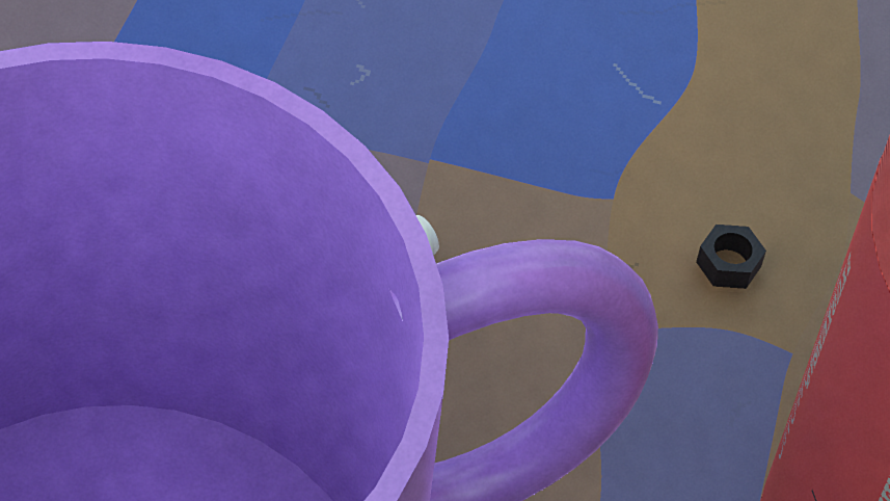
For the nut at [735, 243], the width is 0.4 inches.
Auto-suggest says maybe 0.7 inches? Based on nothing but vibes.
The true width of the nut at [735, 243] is 0.4 inches.
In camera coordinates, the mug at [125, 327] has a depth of 14.2 inches.
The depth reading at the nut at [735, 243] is 15.7 inches.
